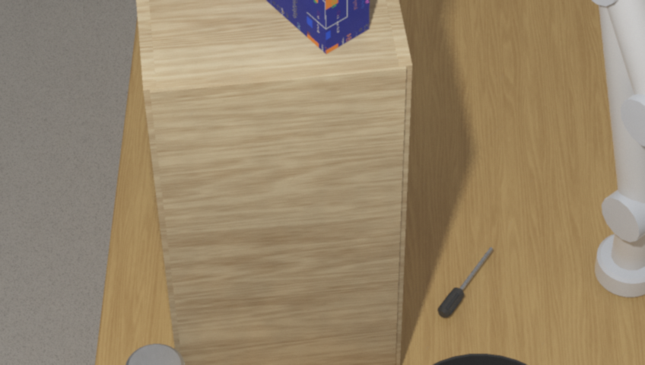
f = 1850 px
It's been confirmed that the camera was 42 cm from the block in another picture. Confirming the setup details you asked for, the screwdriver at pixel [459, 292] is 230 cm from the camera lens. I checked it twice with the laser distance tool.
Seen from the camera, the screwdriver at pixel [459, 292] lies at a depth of 230 cm.
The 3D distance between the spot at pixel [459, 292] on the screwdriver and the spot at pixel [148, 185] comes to 44 cm.
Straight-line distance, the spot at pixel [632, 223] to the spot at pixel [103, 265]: 124 cm.
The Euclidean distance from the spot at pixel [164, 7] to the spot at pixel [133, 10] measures 172 cm.
